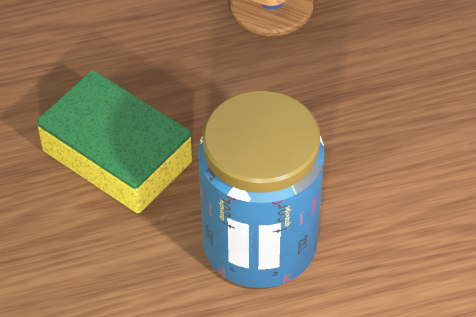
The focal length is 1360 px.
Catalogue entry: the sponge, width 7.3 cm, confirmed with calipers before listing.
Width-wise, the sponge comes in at 7.3 cm.
